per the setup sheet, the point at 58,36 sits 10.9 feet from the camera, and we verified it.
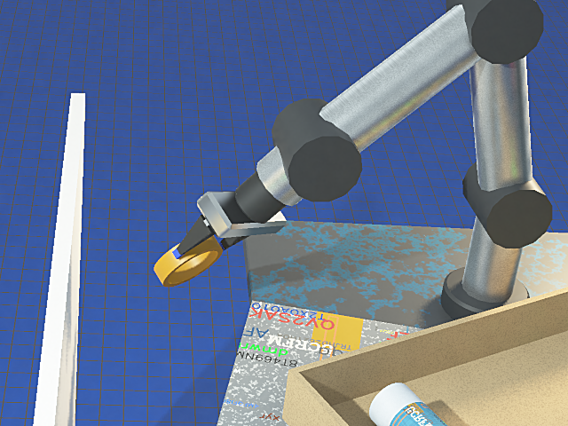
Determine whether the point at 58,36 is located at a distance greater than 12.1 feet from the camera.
no
